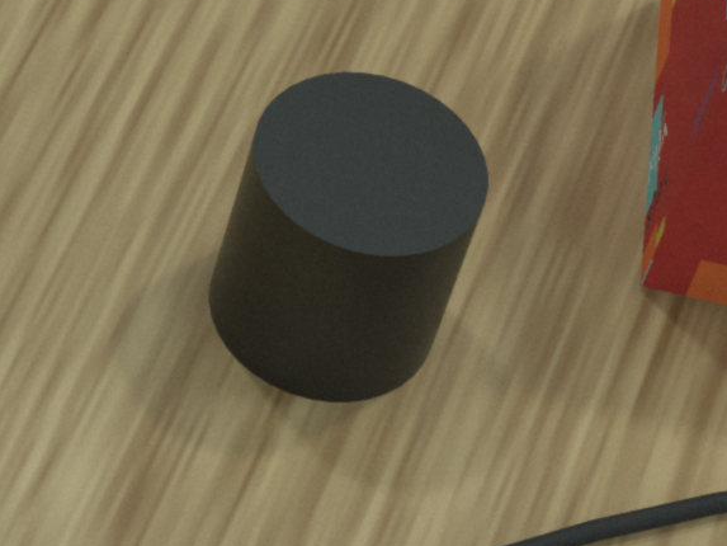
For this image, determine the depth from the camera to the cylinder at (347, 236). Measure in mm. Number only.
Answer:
624
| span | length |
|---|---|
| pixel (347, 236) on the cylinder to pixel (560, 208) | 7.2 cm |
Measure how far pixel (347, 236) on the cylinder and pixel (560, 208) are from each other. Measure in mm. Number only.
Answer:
72
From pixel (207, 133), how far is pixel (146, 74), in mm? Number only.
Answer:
15
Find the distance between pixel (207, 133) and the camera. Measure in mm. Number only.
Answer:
679
